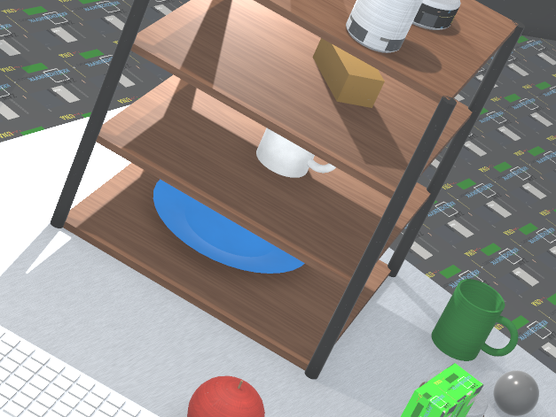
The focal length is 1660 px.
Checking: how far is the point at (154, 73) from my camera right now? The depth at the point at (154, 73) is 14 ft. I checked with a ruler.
14 ft
